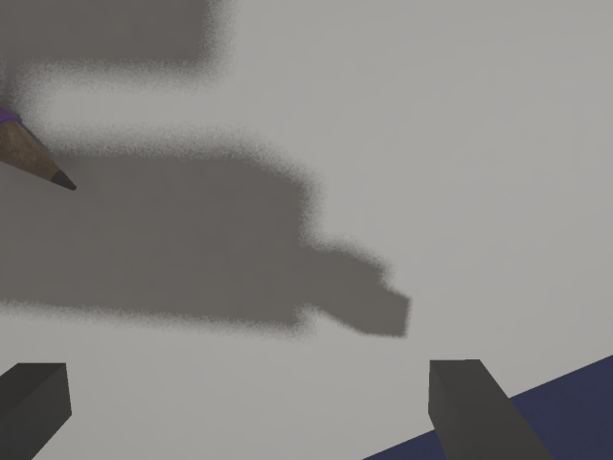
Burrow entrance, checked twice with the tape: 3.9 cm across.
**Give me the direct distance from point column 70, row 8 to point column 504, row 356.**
16.9 cm

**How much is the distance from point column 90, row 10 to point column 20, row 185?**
6.5 cm

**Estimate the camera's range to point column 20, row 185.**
16.1 cm

